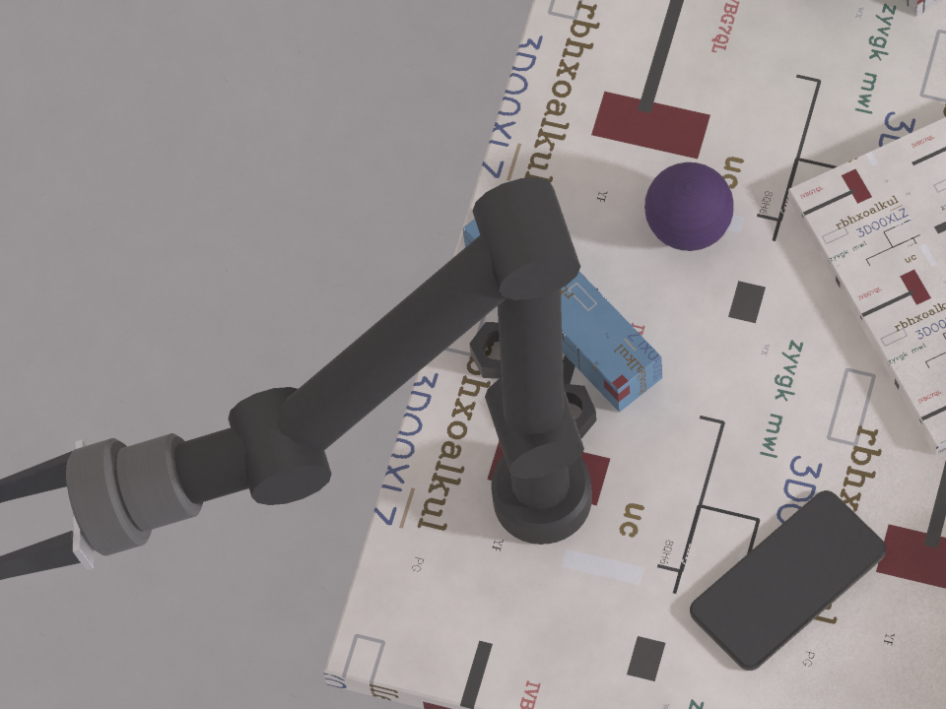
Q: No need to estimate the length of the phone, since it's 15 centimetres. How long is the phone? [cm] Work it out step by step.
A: Physical size ≈ 15.0 cm, as given
There's nothing to calculate: the length is 15.0 cm.
